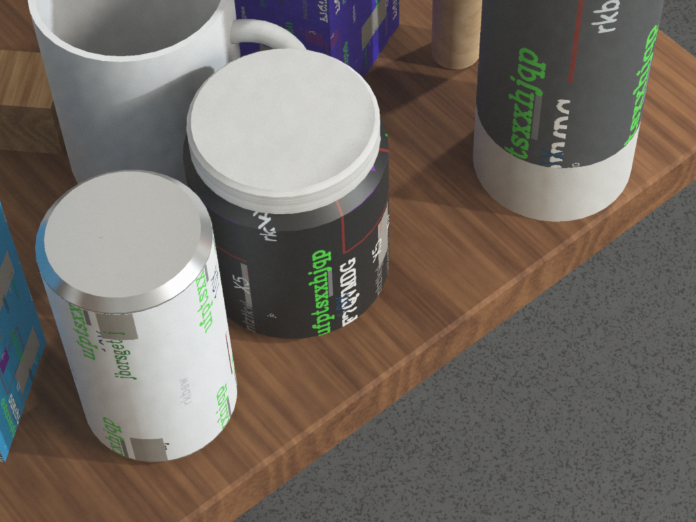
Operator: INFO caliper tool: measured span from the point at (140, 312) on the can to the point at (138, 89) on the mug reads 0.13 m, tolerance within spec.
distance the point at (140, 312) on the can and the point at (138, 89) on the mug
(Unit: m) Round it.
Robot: 0.13 m
